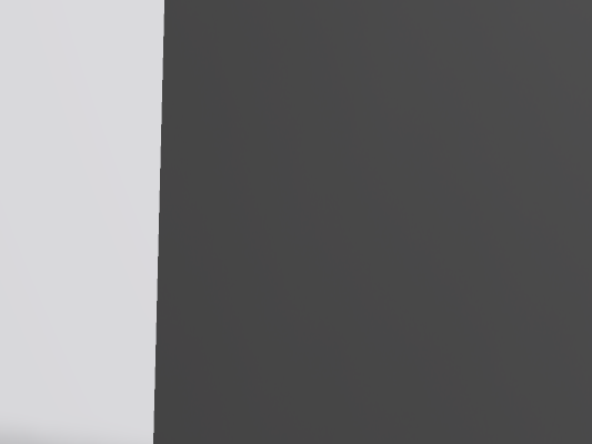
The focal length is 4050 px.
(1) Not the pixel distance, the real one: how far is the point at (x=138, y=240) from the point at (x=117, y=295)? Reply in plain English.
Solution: The point at (x=138, y=240) and the point at (x=117, y=295) are 6.7 centimeters apart.
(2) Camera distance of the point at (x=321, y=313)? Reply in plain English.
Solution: Seen from the camera, the point at (x=321, y=313) lies at a depth of 75.2 centimeters.
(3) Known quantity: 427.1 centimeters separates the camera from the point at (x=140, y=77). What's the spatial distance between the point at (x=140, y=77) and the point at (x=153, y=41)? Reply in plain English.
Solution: The Euclidean distance from the point at (x=140, y=77) to the point at (x=153, y=41) measures 4.2 centimeters.
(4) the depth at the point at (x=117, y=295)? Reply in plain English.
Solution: The z-distance from the camera to the point at (x=117, y=295) is 432.5 centimeters.
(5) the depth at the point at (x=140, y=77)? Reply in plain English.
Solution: The point at (x=140, y=77) sits 427.1 centimeters from the camera.
